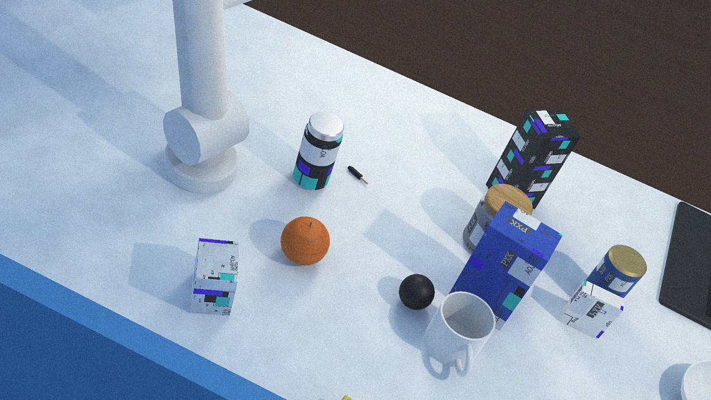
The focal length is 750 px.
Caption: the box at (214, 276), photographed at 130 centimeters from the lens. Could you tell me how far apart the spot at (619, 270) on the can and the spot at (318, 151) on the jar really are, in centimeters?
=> 64.7 centimeters
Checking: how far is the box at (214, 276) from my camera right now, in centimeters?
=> 130 centimeters
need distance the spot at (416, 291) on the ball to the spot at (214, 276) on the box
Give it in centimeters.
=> 39.3 centimeters
